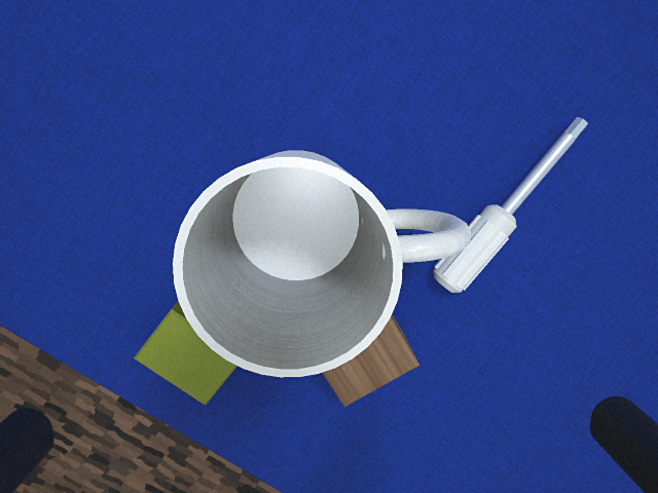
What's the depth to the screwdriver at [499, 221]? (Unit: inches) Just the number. 9.5
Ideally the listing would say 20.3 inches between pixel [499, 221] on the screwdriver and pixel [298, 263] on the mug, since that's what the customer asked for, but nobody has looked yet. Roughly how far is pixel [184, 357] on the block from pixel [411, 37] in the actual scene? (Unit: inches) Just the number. 8.1
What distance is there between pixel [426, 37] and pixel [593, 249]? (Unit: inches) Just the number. 6
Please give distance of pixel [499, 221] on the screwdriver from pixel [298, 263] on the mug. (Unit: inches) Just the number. 4.3
